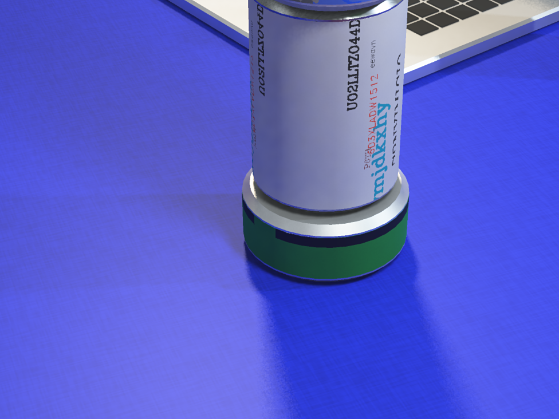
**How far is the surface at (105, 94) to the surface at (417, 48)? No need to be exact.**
20 cm

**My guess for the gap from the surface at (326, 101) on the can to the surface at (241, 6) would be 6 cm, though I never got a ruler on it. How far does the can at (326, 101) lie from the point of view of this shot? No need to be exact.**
56 cm

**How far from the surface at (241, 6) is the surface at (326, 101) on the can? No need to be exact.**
30 cm

